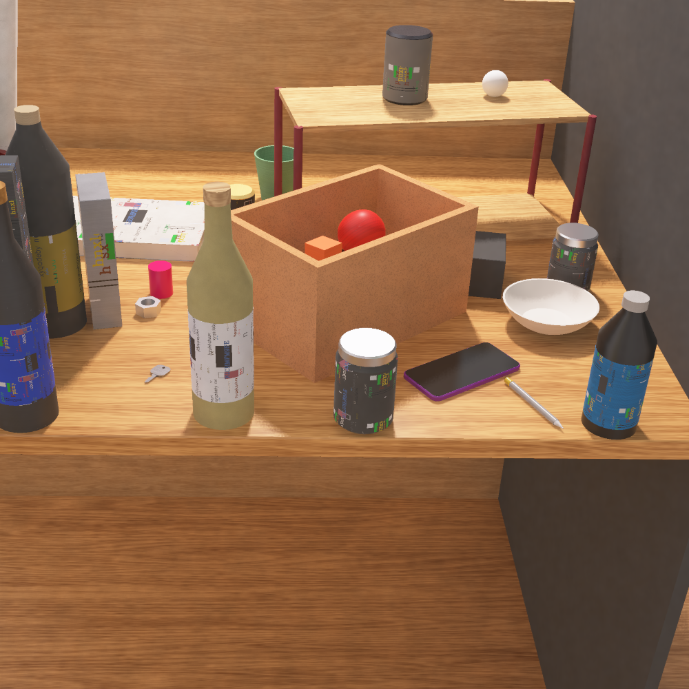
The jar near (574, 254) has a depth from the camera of 149 centimeters.
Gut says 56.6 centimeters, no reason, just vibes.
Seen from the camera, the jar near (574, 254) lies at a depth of 149 centimeters.
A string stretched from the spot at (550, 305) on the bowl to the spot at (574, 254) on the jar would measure 8.4 centimeters.
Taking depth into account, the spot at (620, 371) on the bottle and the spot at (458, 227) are 32.9 centimeters apart.
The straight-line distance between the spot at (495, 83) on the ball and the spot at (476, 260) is 32.9 centimeters.
